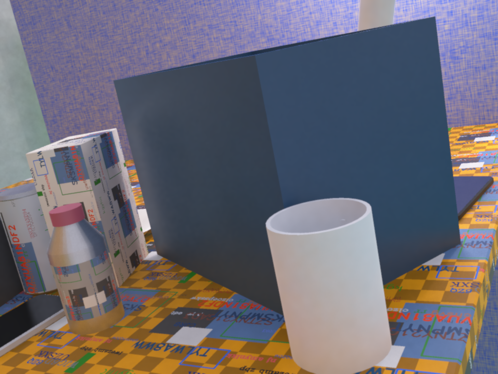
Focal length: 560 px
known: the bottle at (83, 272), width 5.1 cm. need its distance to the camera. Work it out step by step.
True size = 5.1 cm (your figure)
Edge pixels: (53, 276), (110, 260)
Size in pixels = sqrt((110 - 53)^2 + (276 - 260)^2) = 59 px
Distance from the camera = focal length * true size / size in pixels = 560 * 5.1 / 59 = 48.4 cm
